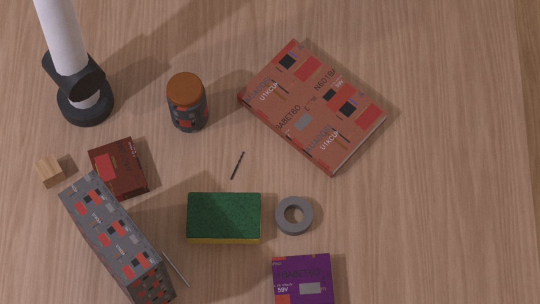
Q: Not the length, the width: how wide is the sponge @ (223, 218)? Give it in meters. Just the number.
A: 0.08
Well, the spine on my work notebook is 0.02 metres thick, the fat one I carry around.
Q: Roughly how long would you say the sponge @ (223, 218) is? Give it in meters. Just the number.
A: 0.11
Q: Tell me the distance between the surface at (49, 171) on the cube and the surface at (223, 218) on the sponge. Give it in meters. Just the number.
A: 0.29
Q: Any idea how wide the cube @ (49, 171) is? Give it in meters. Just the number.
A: 0.03
